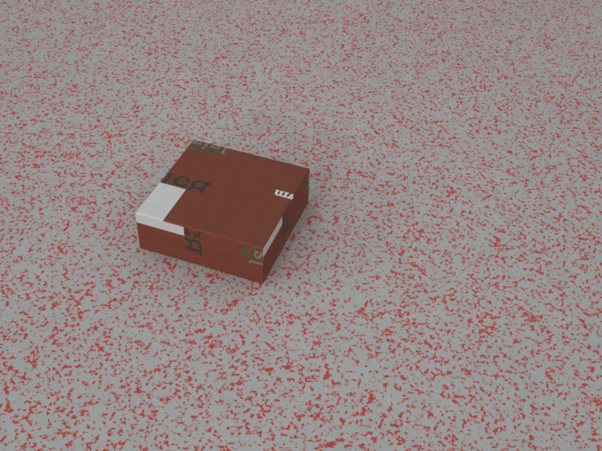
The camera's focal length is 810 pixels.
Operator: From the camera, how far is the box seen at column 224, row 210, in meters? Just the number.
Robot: 0.461
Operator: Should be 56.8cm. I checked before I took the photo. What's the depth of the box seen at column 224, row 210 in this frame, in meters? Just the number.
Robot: 0.568
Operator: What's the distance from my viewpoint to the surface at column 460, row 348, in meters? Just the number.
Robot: 0.529
